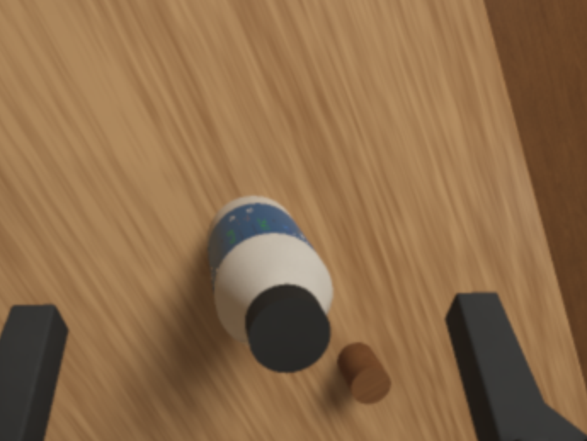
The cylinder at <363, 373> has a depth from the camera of 30.4 cm.
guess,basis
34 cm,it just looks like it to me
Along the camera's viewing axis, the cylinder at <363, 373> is 30.4 cm out.
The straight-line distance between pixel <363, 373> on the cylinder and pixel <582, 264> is 107 cm.
